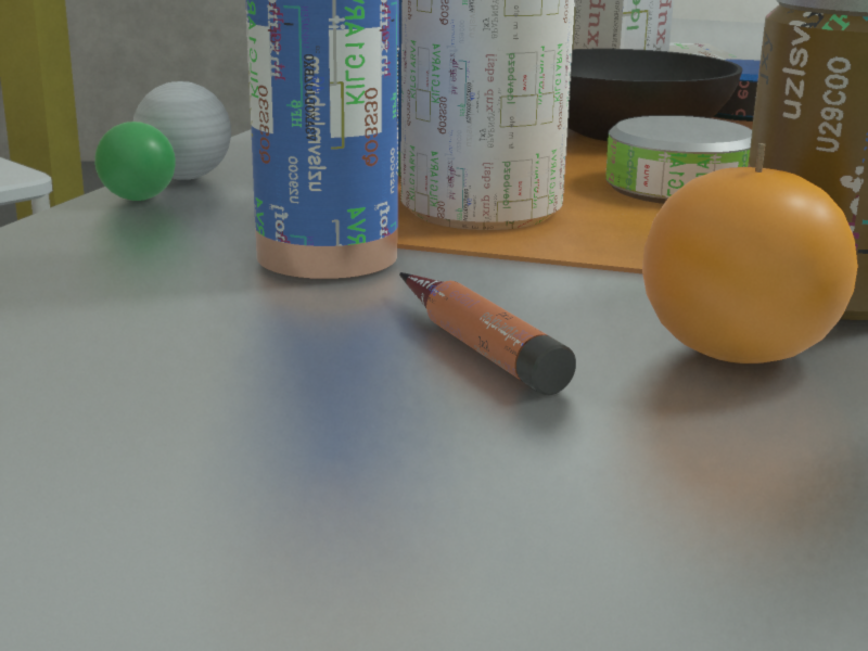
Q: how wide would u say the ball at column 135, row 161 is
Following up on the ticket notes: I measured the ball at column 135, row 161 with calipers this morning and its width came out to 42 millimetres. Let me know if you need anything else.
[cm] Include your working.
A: True span ≈ 4.2 cm (from the question)
So the width is 4.2 cm.
